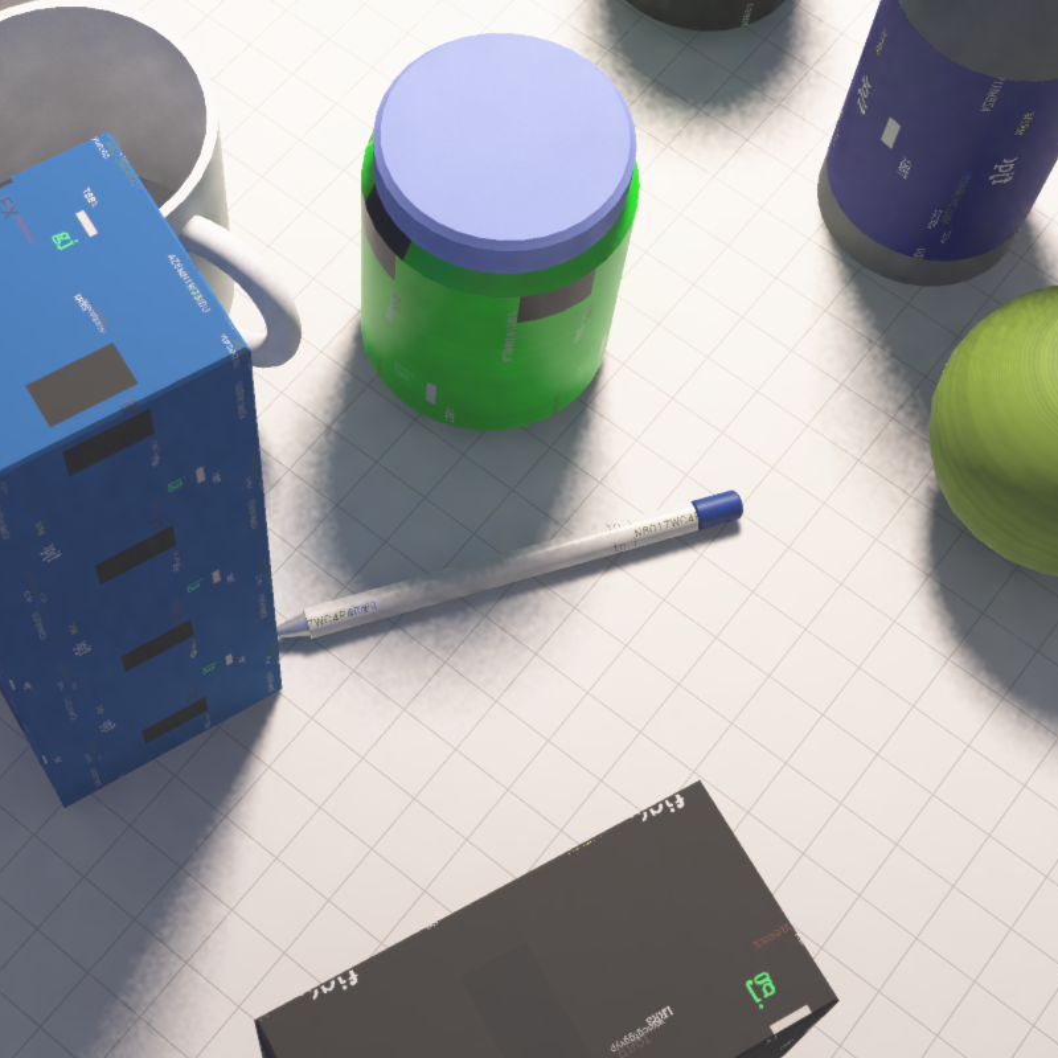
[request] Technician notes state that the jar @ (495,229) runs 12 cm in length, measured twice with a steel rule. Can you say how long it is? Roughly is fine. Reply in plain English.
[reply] The true length of the jar @ (495,229), not its pixel size, is 12 cm.
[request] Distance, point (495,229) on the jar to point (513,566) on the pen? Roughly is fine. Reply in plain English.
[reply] Taking depth into account, point (495,229) on the jar and point (513,566) on the pen are 11 cm apart.
